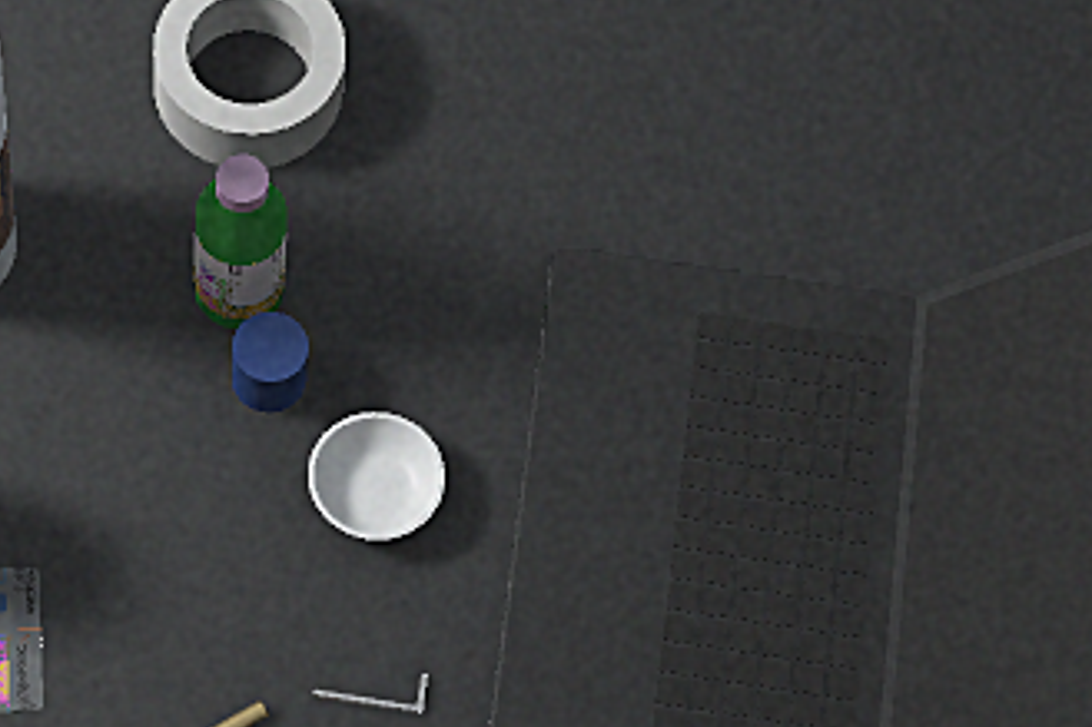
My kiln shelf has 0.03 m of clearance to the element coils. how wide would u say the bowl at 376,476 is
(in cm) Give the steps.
Depth ~ 230.7 cm
Opposite edges: (330, 429), (424, 523)
Apparent span = sqrt((424 - 330)**2 + (523 - 429)**2) = 133 px
Focal length ~ 3990 px
True span = depth * apparent span / focal length = 230.7 * 133 / 3990 = 7.7 cm
